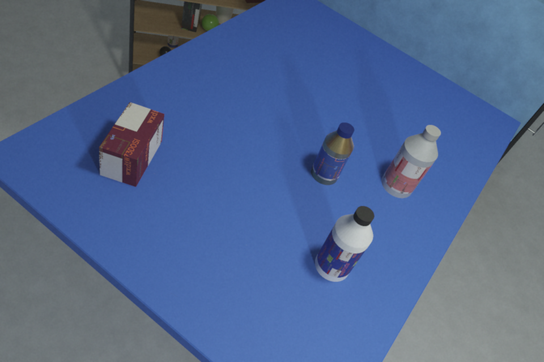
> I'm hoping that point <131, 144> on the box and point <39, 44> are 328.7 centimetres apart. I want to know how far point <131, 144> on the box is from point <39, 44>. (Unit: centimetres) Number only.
186.2
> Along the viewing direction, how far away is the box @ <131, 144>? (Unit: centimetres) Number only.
87.4
